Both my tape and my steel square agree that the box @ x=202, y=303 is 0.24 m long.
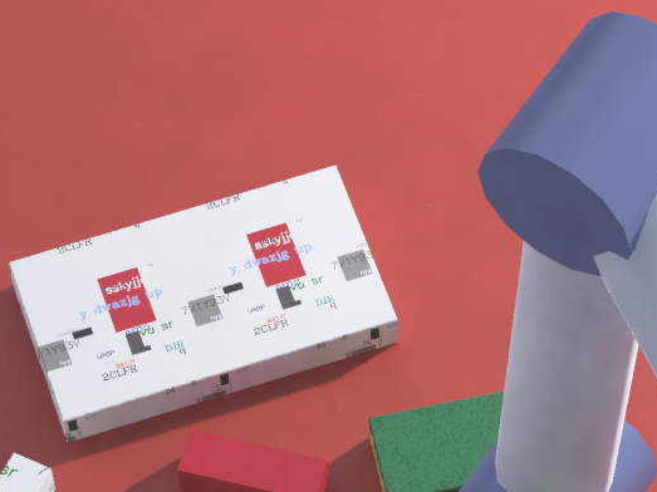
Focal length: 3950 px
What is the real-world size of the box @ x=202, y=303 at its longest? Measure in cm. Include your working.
Physical span ≈ 24.0 cm, as given
Answer: 24.0 cm
